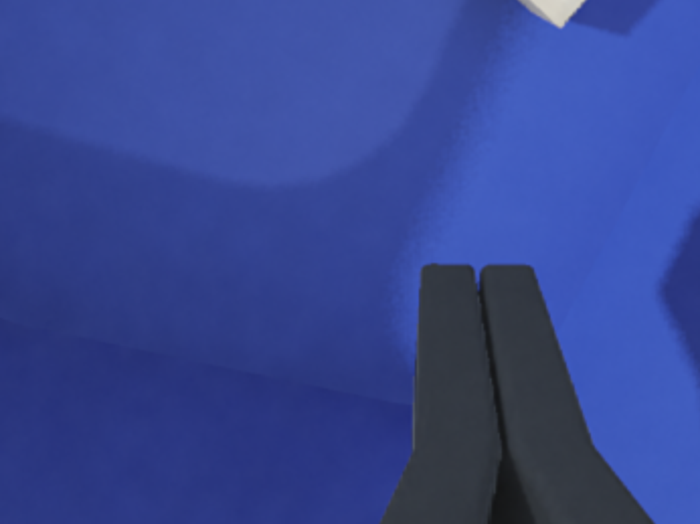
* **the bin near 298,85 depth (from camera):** 18.5cm
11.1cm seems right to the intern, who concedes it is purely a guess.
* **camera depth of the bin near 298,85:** 18.5cm
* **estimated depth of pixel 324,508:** 18.6cm
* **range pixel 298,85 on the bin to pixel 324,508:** 9.2cm
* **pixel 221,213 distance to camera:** 19.7cm
